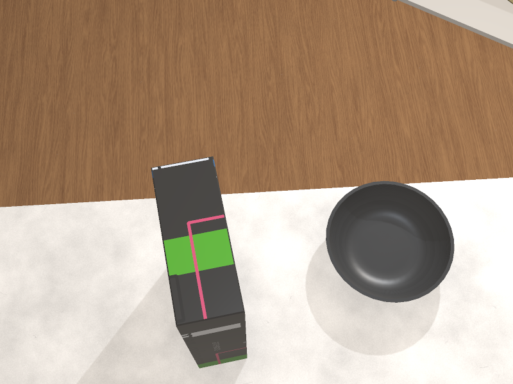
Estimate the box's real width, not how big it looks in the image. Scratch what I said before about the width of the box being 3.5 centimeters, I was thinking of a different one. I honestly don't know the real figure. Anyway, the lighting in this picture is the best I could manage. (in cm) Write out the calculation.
Depth ≈ 38.4 cm
Opposite edges: (167, 269), (233, 257)
Size in the image = sqrt((233 - 167)^2 + (269 - 257)^2) = 67 px
Focal length ≈ 640 px
Real size = depth * size in the image / focal length = 38.4 * 67 / 640 = 4.0 cm
